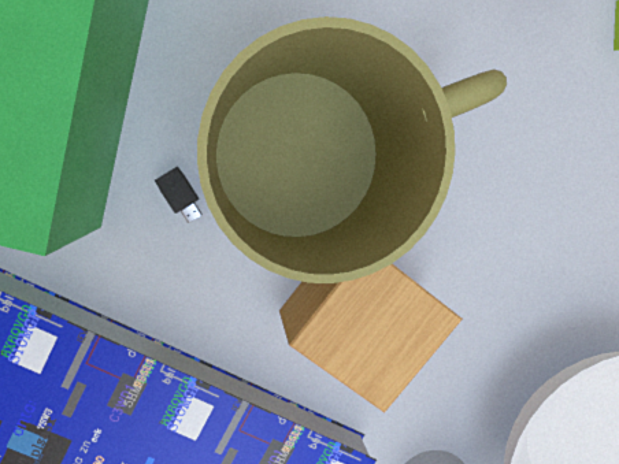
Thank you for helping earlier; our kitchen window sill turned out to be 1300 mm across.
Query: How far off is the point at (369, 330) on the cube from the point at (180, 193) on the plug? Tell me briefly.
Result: About 107 mm.
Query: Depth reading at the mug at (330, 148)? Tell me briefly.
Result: Depth: 255 mm.
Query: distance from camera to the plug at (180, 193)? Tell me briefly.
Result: 245 mm.
